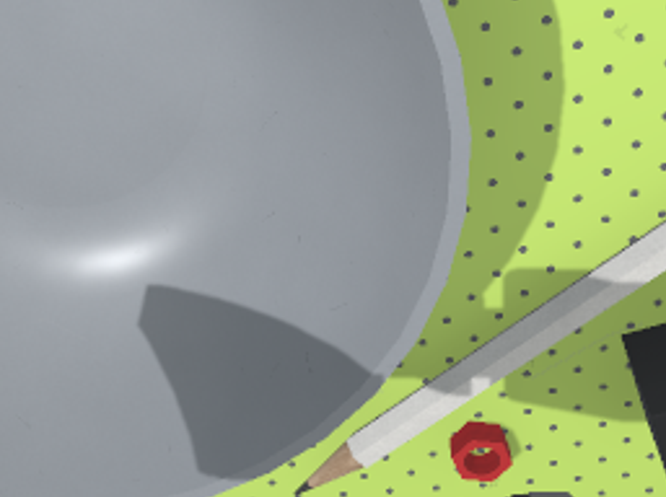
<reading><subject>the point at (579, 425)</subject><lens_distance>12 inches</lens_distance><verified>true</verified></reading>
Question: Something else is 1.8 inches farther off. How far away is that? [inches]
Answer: That comes to 13.8 inches.

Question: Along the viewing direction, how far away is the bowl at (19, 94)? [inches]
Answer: It's 9.5 inches away.

